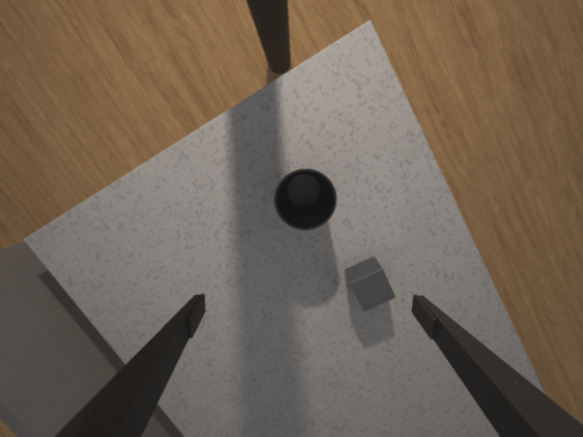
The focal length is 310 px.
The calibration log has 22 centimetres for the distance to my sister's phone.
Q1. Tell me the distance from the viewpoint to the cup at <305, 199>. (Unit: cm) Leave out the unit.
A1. 46.6

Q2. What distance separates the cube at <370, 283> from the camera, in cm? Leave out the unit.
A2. 44.7

